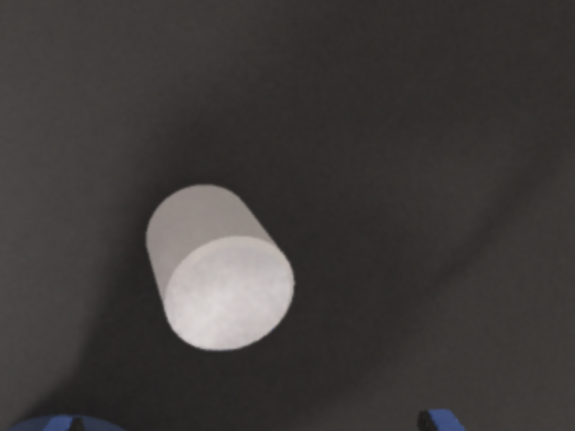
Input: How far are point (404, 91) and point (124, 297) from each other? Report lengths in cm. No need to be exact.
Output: 8 centimetres
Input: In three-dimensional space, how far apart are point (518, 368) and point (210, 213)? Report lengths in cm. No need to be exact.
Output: 16 centimetres
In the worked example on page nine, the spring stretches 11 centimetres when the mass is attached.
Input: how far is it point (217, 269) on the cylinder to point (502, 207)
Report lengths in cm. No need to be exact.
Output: 10 centimetres
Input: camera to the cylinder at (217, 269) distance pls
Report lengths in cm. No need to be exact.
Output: 9 centimetres
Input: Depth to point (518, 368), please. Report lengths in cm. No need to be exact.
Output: 20 centimetres
